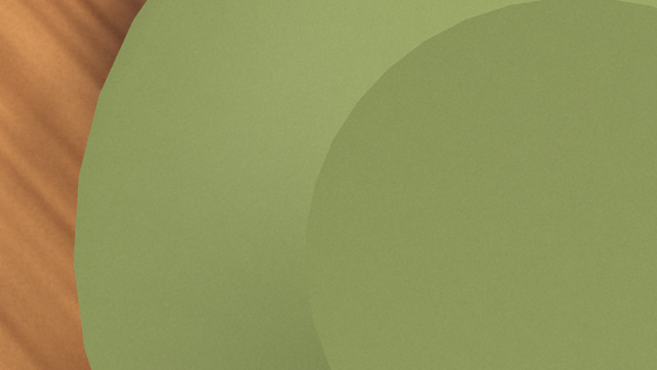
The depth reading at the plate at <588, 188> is 383 mm.
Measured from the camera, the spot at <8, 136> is 393 mm away.
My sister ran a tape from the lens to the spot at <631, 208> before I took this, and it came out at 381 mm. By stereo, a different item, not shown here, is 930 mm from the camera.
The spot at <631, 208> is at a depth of 381 mm.
